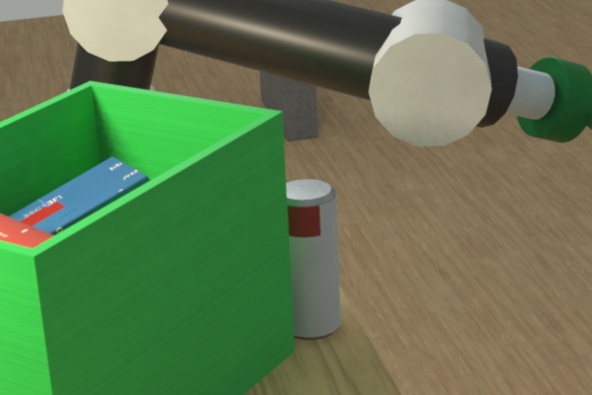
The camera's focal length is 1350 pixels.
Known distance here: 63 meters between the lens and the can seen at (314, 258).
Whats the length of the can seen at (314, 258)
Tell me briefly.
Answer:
Estimated 0.141 meters.
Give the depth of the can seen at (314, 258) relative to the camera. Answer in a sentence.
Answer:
Roughly 1.152 meters. The 63 meters figure must have the wrong number or unit.
